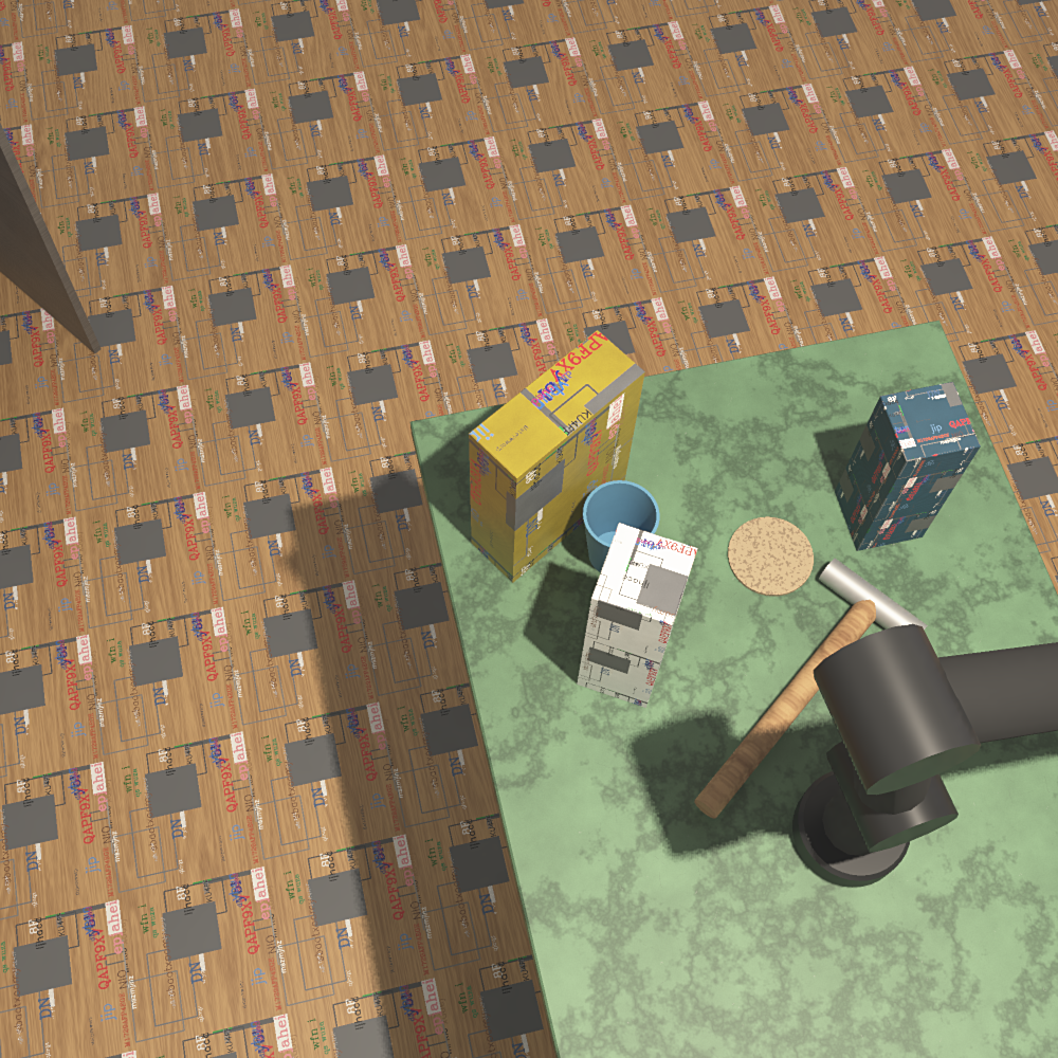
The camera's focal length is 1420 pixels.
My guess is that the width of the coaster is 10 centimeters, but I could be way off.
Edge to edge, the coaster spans 8.5 centimeters.
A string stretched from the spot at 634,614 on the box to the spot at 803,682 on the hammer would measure 25.6 centimeters.
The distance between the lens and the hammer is 134.4 centimeters.
